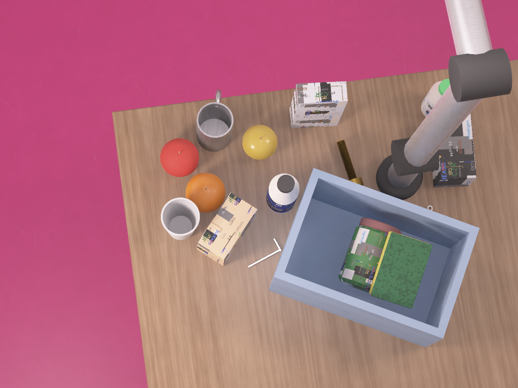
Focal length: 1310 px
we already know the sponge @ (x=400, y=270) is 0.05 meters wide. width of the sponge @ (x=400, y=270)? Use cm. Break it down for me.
True size = 5.0 cm (as stated)
So the width is 5.0 cm.
